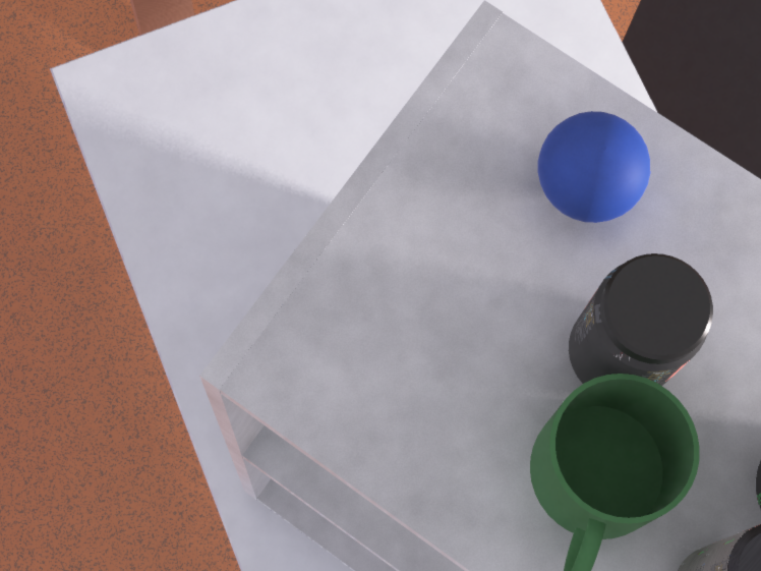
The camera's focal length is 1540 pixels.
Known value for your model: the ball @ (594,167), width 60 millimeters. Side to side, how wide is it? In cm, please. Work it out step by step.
True span = 6.0 cm (given)
There's nothing to calculate: the width is 6.0 cm.
